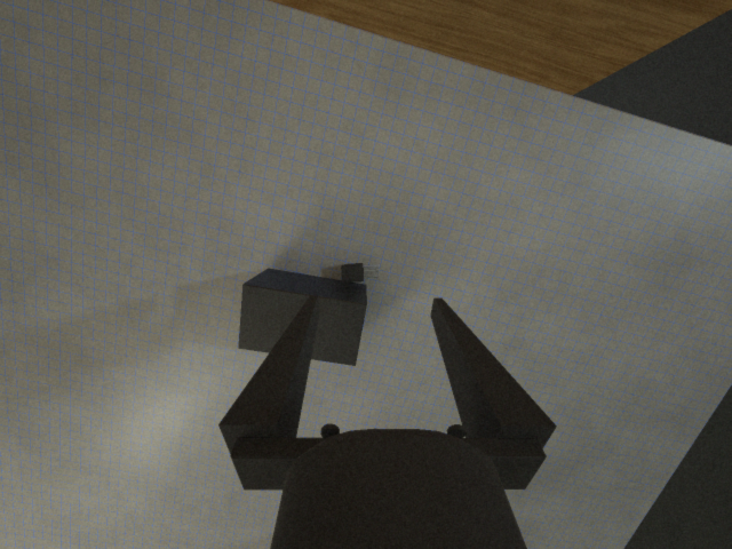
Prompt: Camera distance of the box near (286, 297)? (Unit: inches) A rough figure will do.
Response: 8

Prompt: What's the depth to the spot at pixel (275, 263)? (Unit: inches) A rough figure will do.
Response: 10

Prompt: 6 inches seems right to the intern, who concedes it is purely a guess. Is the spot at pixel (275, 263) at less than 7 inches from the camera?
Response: no

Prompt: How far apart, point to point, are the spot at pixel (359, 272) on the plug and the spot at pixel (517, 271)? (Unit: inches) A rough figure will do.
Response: 6

